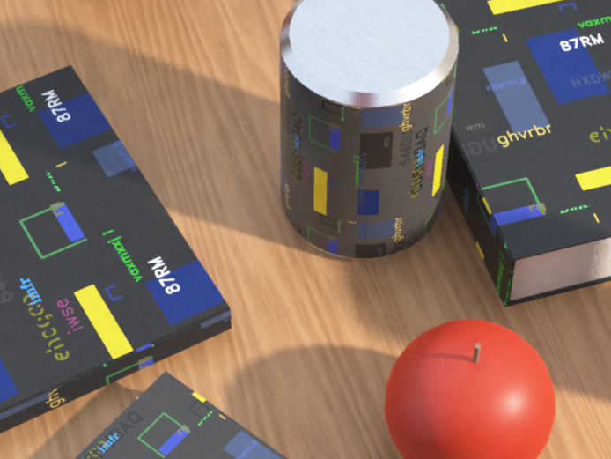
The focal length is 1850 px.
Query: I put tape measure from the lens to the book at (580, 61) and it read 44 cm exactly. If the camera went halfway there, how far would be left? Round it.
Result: 22 cm
